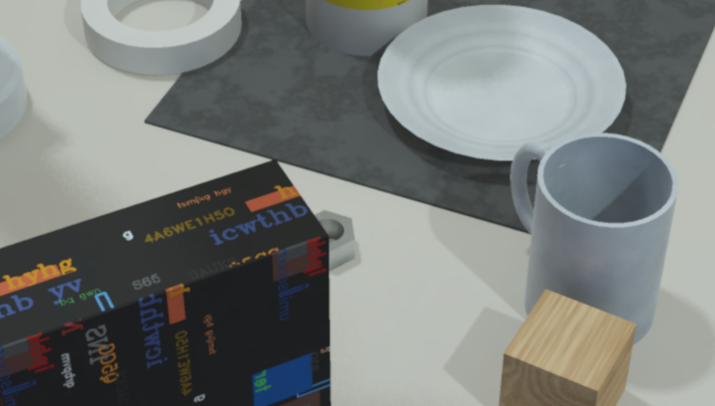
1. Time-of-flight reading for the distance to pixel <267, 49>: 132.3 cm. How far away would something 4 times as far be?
529.2 cm.
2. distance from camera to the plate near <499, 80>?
About 128.7 cm.
